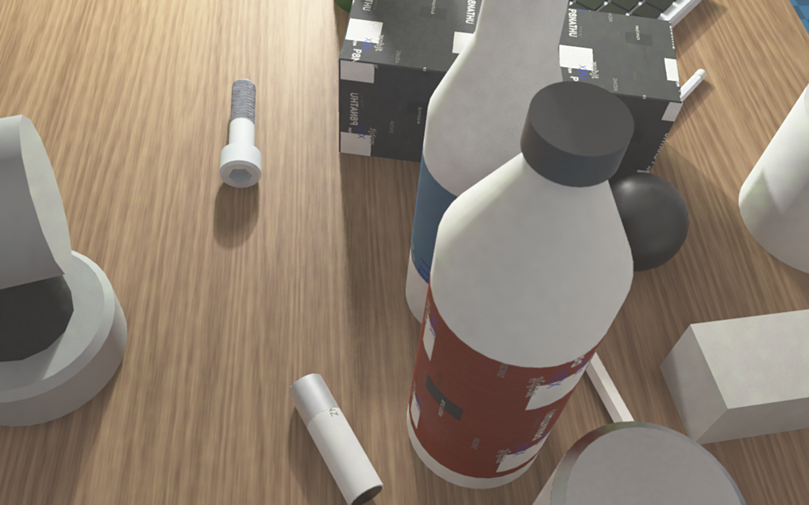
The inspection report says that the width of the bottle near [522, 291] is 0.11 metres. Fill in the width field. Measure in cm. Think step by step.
Real size = 11.0 cm (given)
There's nothing to calculate: the width is 11.0 cm.
